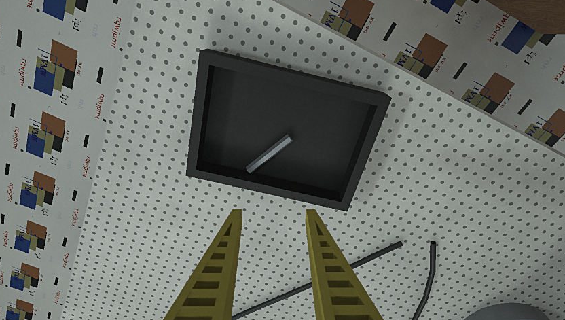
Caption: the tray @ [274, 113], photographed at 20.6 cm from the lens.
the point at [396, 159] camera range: 22 cm
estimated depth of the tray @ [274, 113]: 20.6 cm
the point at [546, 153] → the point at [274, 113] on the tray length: 20 cm
